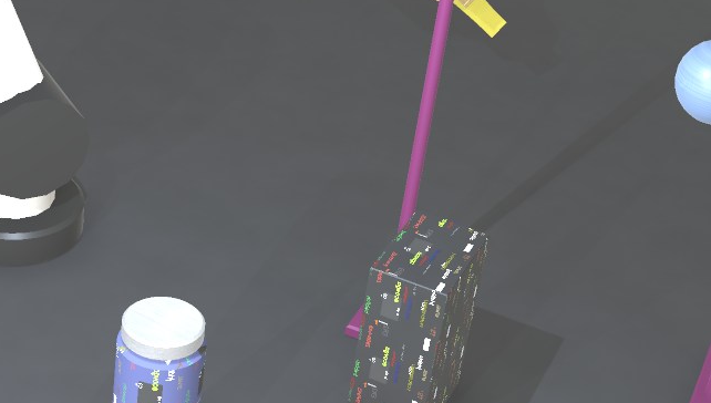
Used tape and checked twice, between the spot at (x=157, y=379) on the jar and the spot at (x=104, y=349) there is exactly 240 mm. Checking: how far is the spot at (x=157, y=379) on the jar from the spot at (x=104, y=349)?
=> 240 mm
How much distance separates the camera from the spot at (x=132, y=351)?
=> 1191 mm
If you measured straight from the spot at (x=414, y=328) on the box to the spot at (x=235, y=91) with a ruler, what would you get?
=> 622 mm
